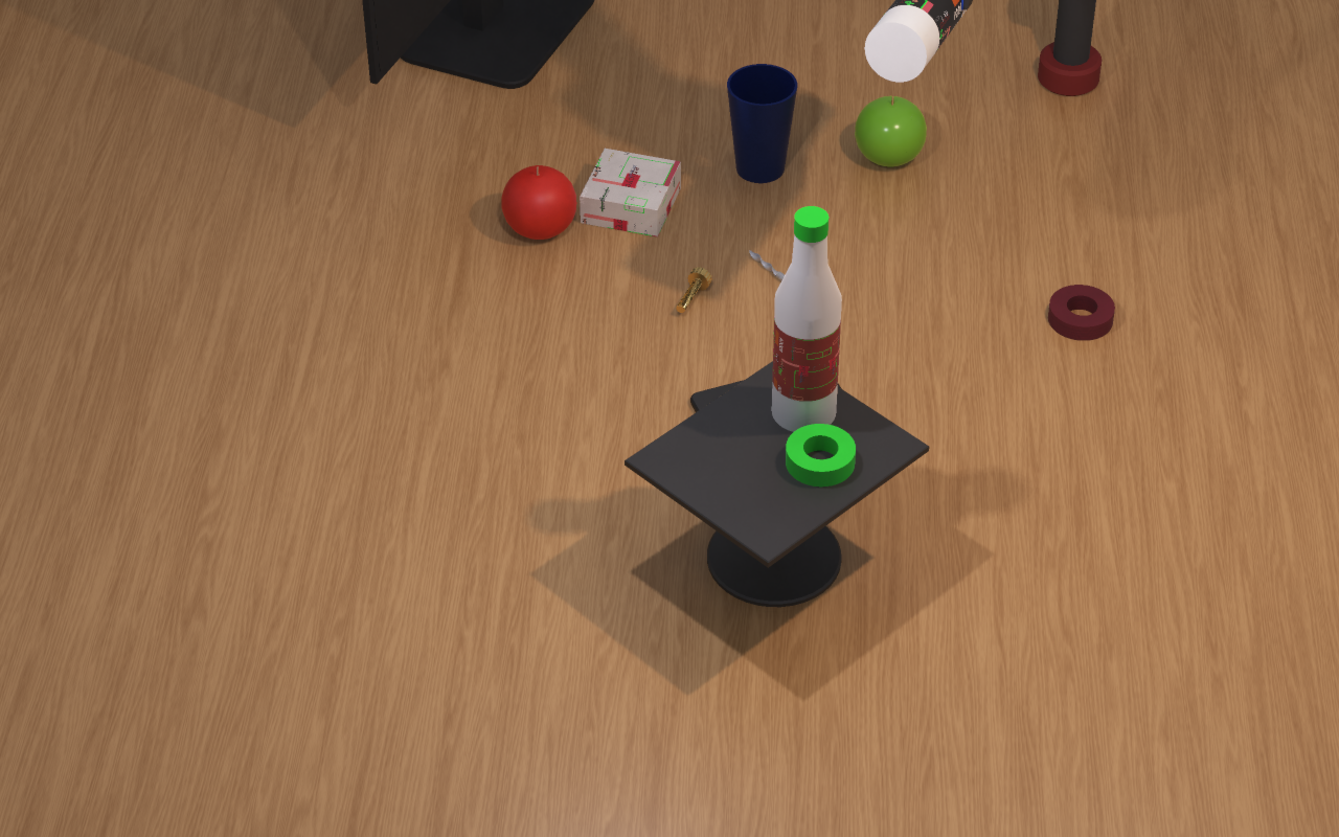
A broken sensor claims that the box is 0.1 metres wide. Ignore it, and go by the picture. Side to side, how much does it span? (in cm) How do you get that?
Distance from the camera ≈ 294.3 cm
Edge pixels: (586, 184), (673, 200)
Size in the image = √((673 − 586)² + (200 − 184)²) = 88 px
Focal length ≈ 2720 px
True size = distance from the camera × size in the image / focal length = 294.3 × 88 / 2720 = 9.5 cm
